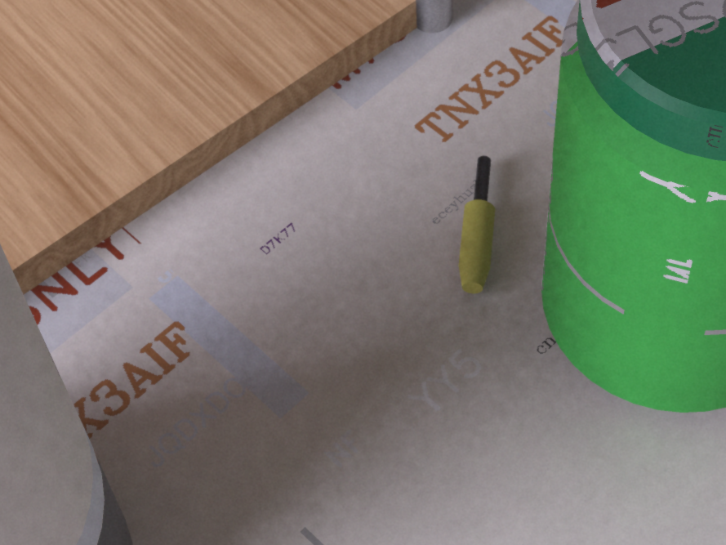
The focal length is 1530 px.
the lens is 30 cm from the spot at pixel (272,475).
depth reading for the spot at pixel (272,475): 30 cm
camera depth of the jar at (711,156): 23 cm
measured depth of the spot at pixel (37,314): 32 cm
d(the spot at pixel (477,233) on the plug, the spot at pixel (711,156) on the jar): 9 cm
